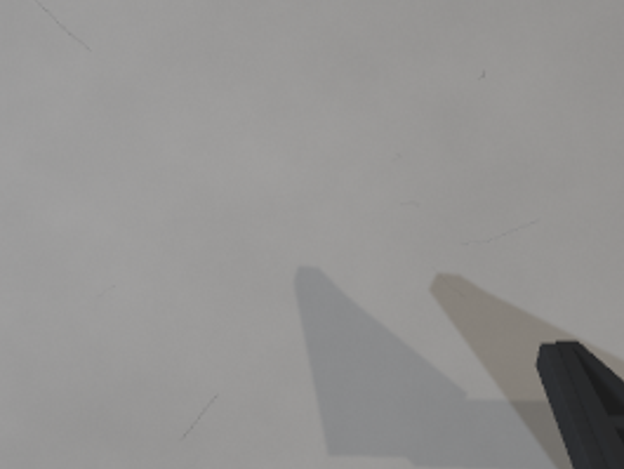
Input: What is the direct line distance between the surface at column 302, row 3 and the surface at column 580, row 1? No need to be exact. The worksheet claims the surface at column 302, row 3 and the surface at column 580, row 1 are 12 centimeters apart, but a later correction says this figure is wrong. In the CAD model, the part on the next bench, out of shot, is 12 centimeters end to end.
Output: 7 centimeters
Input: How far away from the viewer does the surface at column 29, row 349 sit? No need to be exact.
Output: 21 centimeters
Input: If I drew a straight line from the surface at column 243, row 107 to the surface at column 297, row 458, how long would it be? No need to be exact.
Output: 10 centimeters
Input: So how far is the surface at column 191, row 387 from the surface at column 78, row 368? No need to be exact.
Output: 3 centimeters
